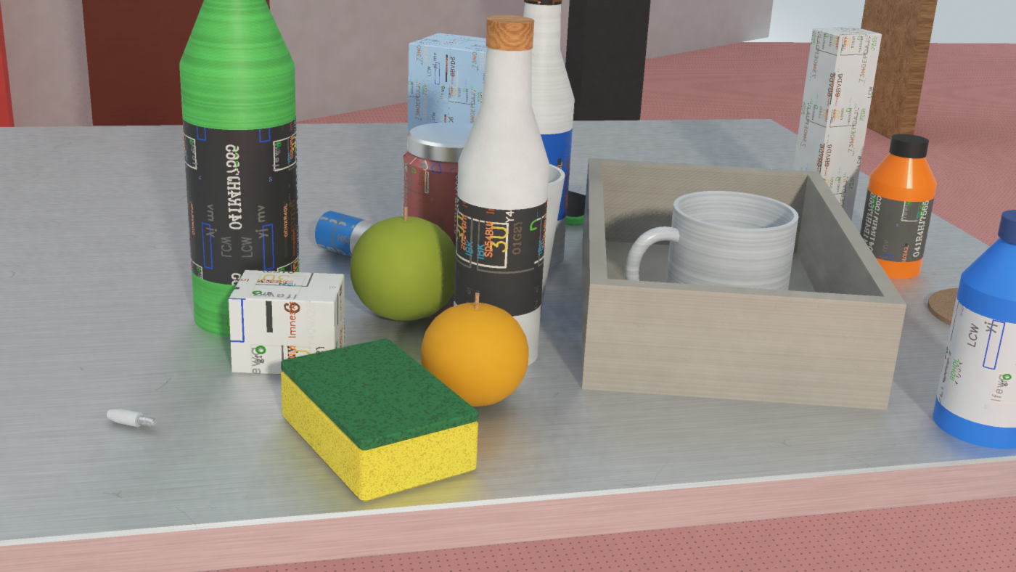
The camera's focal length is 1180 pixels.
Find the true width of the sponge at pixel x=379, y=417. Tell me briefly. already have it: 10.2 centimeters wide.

The sponge at pixel x=379, y=417 measures 10.2 centimeters across.

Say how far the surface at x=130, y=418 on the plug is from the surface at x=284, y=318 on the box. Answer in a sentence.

The 3D distance between the surface at x=130, y=418 on the plug and the surface at x=284, y=318 on the box comes to 11.7 centimeters.

